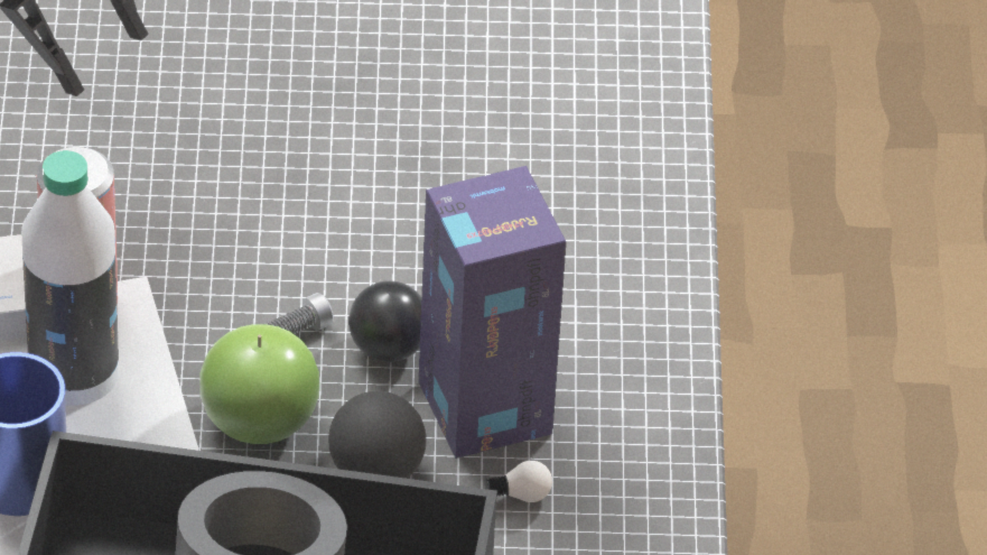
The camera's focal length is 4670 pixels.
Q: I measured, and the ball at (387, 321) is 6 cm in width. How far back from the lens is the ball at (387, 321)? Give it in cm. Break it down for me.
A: Real size ≈ 6.0 cm, as given
Opposite edges: (348, 321), (420, 321)
Size in the image = 420 - 348 = 72 px
Distance = focal length · real size / size in the image = 4670 · 6.0 / 72 = 389.2 cm
